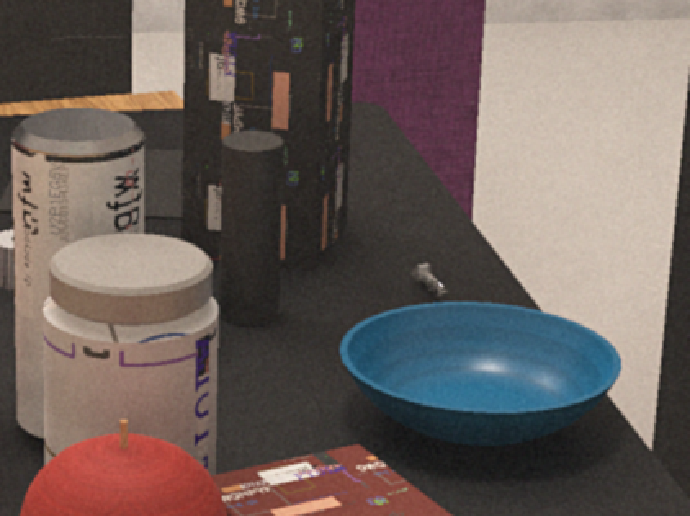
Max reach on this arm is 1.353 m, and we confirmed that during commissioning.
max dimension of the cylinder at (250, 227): 0.091 m
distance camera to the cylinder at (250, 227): 1.085 m
